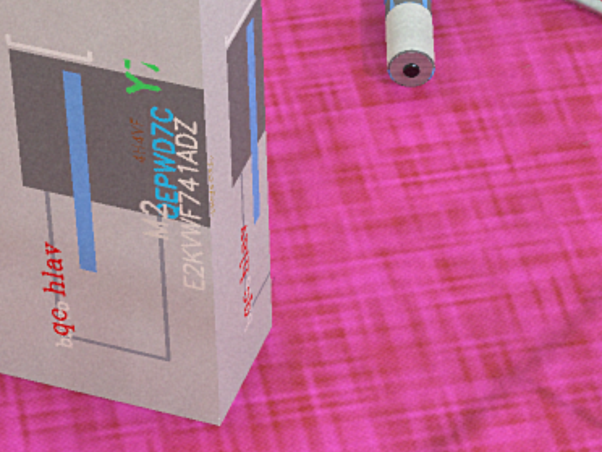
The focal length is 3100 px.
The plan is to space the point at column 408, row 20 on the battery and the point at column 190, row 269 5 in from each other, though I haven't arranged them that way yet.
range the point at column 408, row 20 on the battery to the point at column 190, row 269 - 7 in.
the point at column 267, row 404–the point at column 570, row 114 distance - 6 in.
